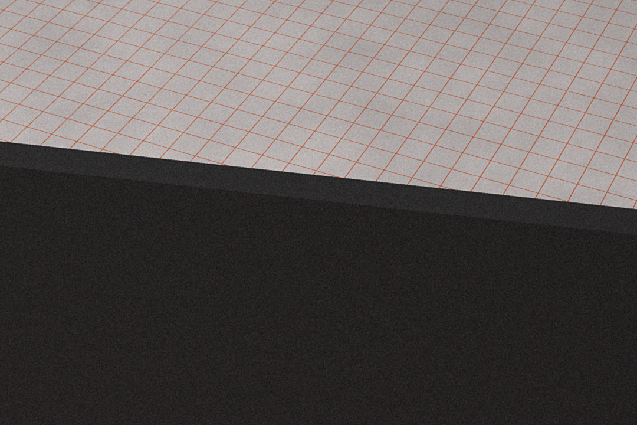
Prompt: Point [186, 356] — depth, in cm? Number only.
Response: 40.4

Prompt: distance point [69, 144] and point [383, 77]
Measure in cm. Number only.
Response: 16

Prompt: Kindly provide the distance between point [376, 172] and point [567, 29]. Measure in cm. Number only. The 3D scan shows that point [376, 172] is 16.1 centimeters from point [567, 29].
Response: 16.1

